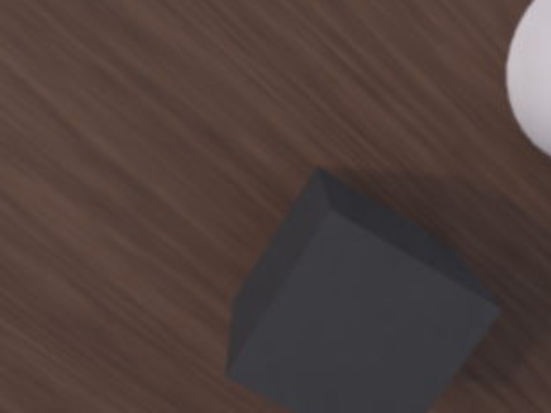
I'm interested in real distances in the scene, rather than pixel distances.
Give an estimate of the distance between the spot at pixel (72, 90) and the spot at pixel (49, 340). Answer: About 0.09 m.
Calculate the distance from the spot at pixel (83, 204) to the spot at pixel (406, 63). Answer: About 0.118 m.
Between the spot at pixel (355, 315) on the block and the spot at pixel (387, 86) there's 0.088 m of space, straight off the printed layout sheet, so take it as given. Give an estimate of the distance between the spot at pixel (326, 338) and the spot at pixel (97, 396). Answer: About 0.117 m.
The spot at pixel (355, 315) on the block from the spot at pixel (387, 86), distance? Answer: 0.088 m.
